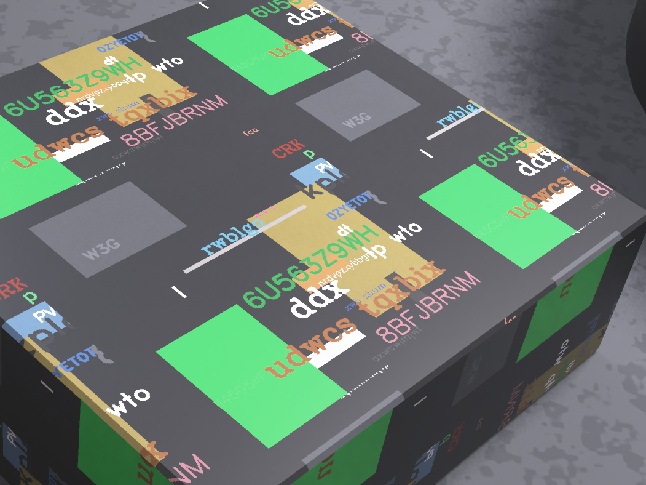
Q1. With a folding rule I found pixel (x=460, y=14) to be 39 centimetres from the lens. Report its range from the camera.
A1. 39 centimetres

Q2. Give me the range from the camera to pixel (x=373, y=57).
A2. 28.8 centimetres

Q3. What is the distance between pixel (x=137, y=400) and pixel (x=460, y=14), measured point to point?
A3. 22.2 centimetres

